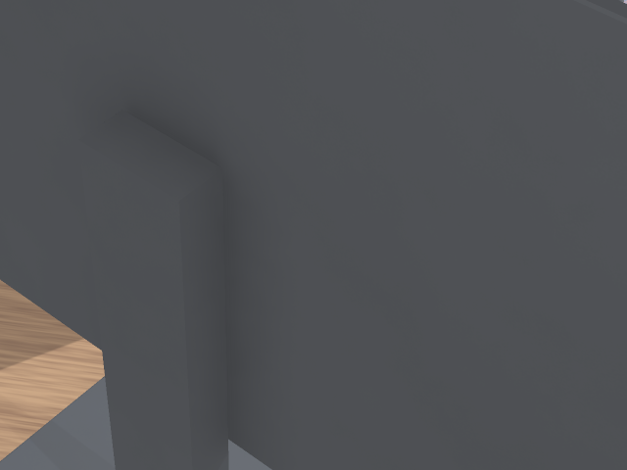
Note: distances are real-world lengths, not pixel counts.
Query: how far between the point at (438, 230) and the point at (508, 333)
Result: 4.4 cm
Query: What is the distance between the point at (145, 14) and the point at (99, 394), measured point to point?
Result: 33.8 cm
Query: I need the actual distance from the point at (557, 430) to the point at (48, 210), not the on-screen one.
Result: 28 cm
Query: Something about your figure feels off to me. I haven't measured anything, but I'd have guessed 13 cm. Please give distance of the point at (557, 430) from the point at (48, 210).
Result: 28 cm
